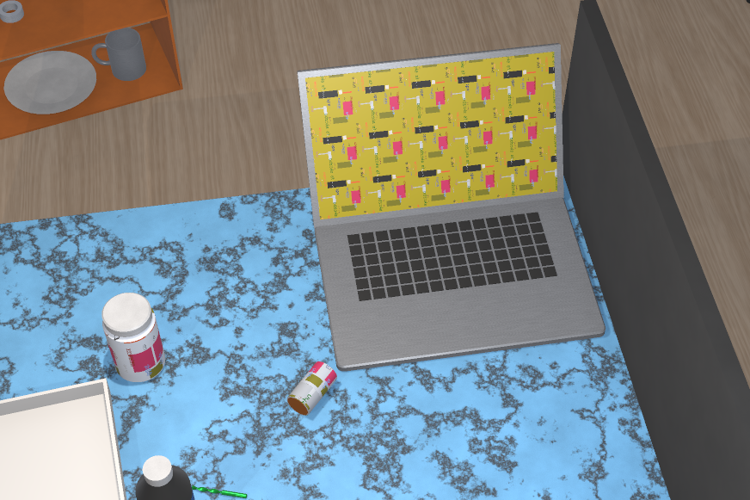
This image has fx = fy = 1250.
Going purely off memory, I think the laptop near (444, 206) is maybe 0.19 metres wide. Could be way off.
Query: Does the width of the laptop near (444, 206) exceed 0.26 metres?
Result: Yes.
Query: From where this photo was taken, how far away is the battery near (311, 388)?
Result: Around 1.51 metres.
